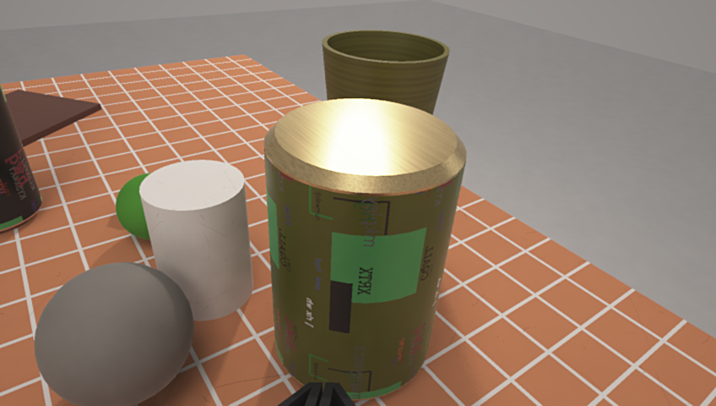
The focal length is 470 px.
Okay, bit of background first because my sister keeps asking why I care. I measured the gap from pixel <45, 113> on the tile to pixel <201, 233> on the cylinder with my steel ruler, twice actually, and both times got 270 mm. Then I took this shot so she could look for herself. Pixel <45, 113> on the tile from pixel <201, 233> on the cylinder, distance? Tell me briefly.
Between pixel <45, 113> on the tile and pixel <201, 233> on the cylinder, the distance is 270 mm.
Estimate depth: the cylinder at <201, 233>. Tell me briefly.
The camera sees the cylinder at <201, 233> at a depth of 177 mm.
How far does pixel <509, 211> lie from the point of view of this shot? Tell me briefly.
The range from the camera to pixel <509, 211> is 1578 mm.
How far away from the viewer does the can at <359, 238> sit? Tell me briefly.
The distance between the lens and the can at <359, 238> is 130 mm.
